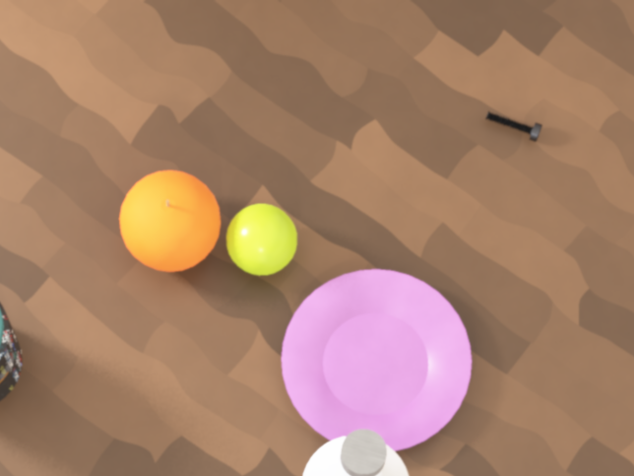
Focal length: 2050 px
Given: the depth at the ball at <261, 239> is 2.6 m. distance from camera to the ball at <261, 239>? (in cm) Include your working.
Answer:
Depth = 260.0 cm, as given
No estimate is needed, so the answer is 260.0 cm.
